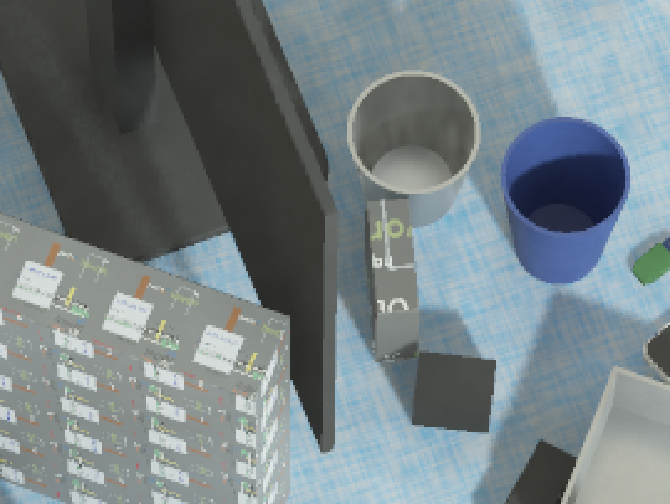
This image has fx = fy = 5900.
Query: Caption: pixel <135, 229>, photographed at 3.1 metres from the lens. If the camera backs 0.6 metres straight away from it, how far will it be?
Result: 3.7 metres
